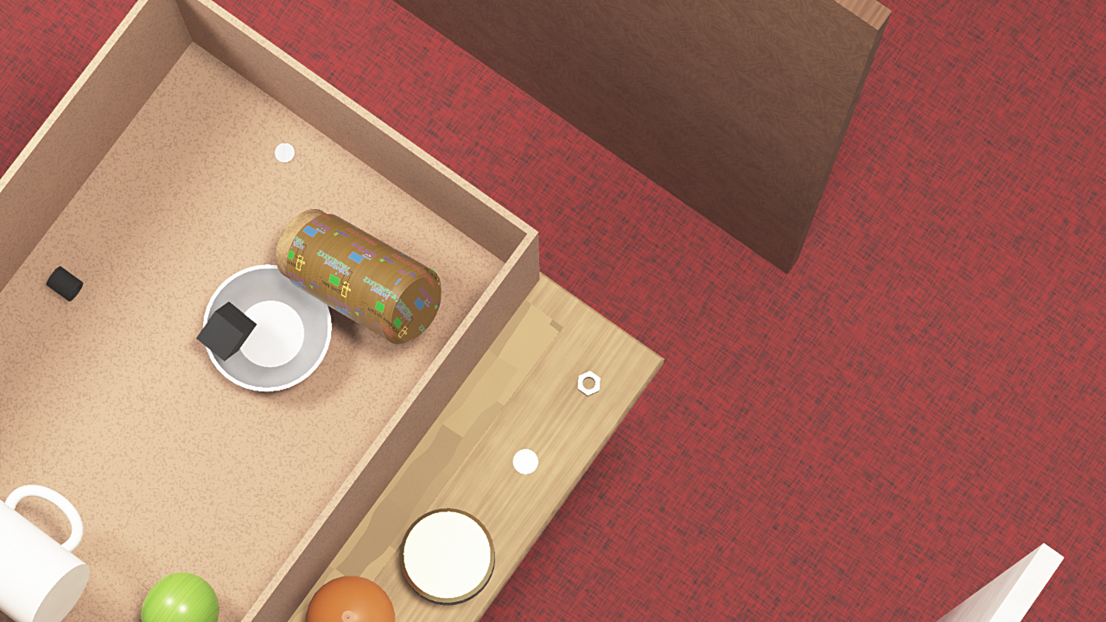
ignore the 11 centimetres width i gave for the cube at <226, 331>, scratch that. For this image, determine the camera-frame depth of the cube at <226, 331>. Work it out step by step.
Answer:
Actual size ≈ 3.7 cm
Edge pixels: (210, 318), (242, 344)
Apparent size = √((242 − 210)² + (344 − 318)²) = 41 px
Focal length ≈ 3310 px
Distance from the camera = focal length × actual size ÷ apparent size = 3310 × 3.7 ÷ 41 = 298.7 cm
